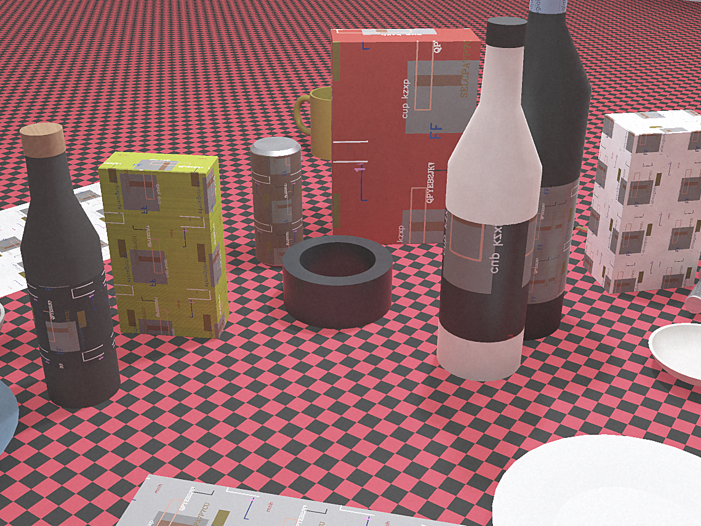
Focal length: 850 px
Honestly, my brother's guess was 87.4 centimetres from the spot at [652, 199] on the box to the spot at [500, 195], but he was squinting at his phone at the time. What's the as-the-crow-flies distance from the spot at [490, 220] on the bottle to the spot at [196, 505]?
Roughly 30.7 centimetres
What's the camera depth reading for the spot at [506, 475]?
Roughly 60.9 centimetres
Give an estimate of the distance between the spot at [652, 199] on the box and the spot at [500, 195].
Roughly 25.1 centimetres
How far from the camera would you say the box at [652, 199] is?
Roughly 83.9 centimetres
